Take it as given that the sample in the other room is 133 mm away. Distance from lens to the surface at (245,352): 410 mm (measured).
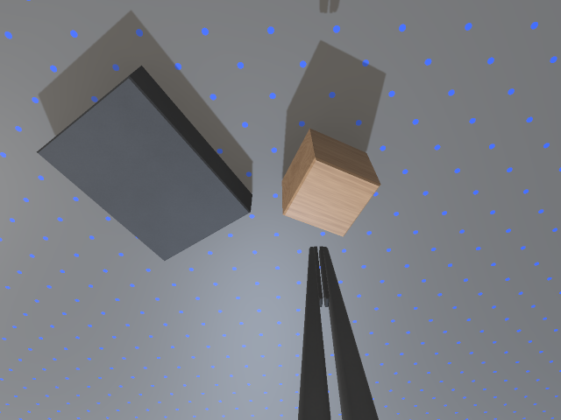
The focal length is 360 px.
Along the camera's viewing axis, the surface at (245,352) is 410 mm out.
